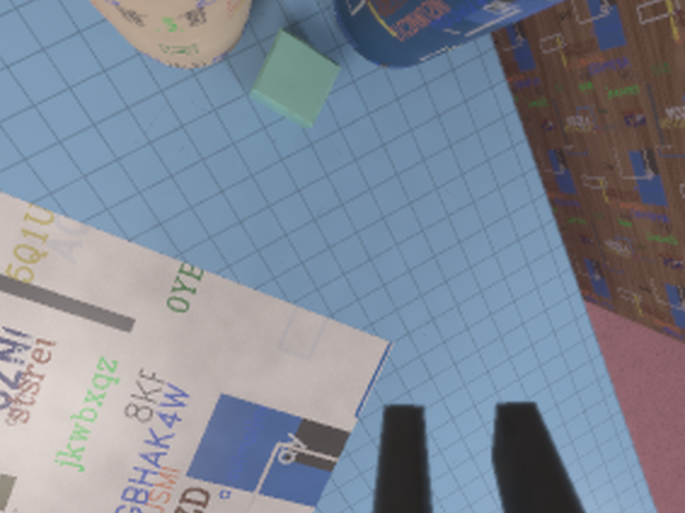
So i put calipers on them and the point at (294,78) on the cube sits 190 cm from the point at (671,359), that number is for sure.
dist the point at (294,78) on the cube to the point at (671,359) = 190 cm
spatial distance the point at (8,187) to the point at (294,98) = 14 cm
